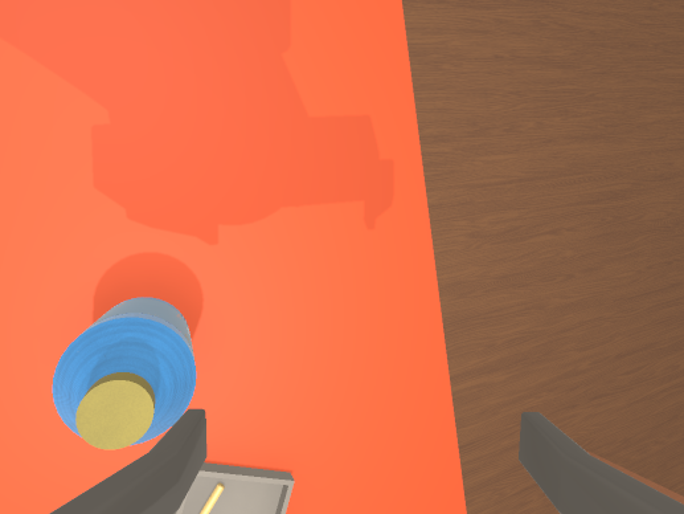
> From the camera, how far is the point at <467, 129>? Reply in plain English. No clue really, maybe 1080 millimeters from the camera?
The point at <467, 129> sits about 1259 millimeters away.
